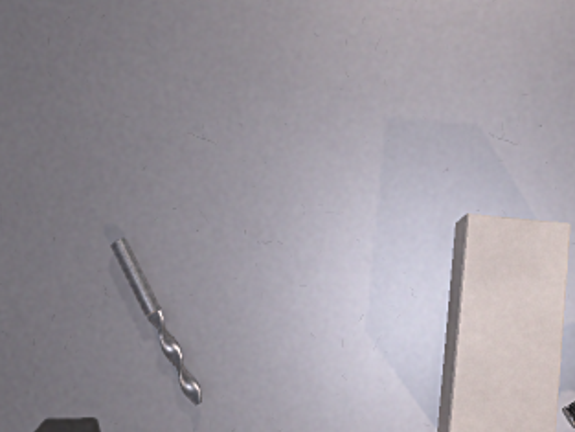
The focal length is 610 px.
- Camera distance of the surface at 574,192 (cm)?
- 31 cm
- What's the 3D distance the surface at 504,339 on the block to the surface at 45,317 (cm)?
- 24 cm
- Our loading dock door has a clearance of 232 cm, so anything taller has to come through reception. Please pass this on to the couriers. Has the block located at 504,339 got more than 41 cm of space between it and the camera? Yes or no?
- no
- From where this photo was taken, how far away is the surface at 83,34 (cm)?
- 37 cm
